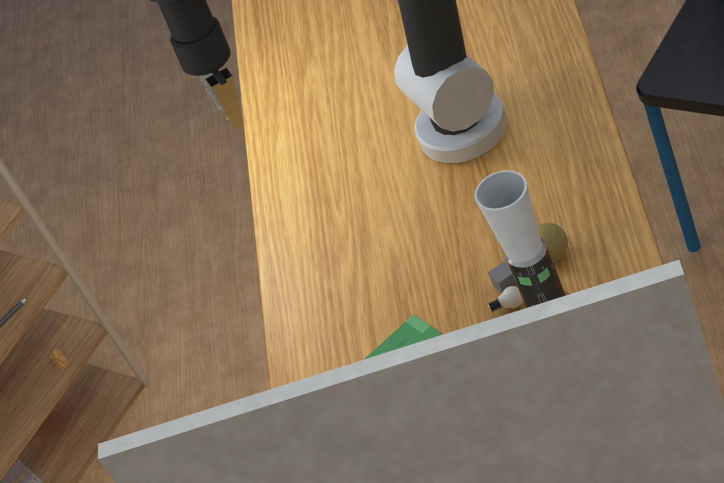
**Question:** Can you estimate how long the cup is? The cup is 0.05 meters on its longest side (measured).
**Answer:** 0.05 meters

